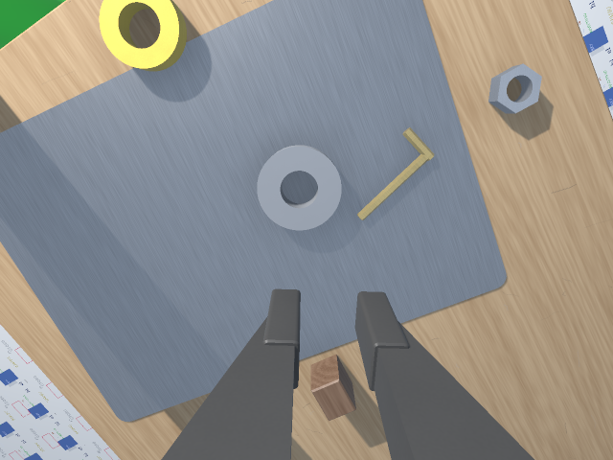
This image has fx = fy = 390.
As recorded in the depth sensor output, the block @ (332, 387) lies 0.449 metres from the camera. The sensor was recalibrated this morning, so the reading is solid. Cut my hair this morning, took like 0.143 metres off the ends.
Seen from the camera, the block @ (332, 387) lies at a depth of 0.449 metres.
